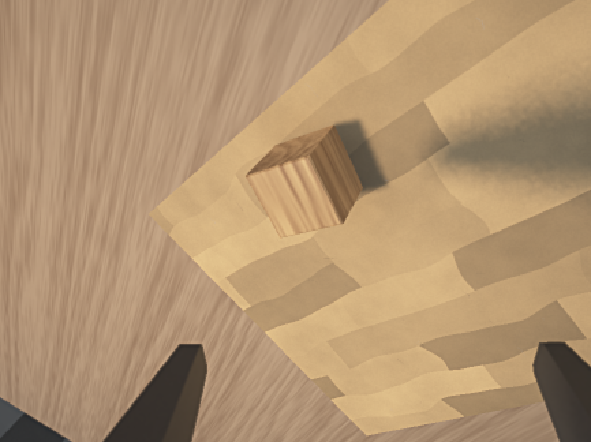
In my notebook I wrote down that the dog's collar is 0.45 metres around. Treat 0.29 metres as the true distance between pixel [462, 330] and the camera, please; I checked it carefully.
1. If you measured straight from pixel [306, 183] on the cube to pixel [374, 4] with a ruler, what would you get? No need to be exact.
0.08 metres
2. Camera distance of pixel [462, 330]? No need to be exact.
0.29 metres
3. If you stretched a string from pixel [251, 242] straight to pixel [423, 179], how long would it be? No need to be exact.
0.13 metres
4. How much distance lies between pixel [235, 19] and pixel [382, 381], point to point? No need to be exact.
0.26 metres
